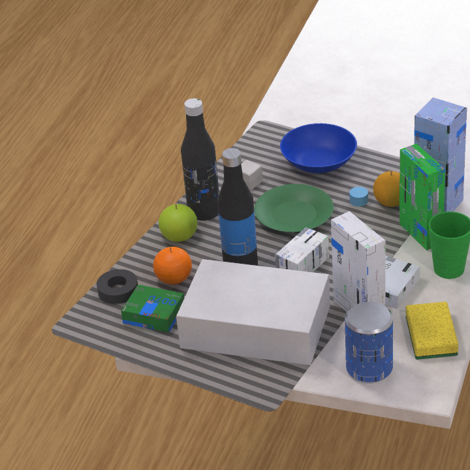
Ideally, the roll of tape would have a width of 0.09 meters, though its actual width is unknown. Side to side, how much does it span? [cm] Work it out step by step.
Depth ~ 236.2 cm
Edges: (97, 289), (137, 283)
Apparent size = sqrt((137 - 97)**2 + (289 - 283)**2) = 40 px
Focal length ~ 1410 px
True size = depth * apparent size / focal length = 236.2 * 40 / 1410 = 6.7 cm
